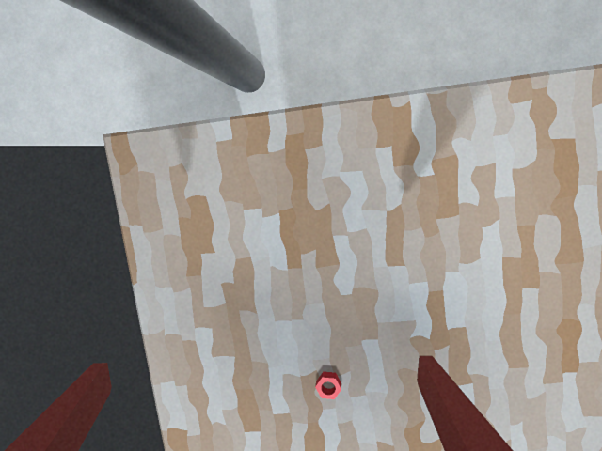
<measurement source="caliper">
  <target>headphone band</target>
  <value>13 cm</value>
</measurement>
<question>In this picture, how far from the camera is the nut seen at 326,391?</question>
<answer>Approximately 25 cm</answer>
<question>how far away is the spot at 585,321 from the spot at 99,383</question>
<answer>Approximately 23.2 cm</answer>
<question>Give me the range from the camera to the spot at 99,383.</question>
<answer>Approximately 14.1 cm</answer>
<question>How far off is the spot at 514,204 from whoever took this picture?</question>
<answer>Approximately 22.3 cm</answer>
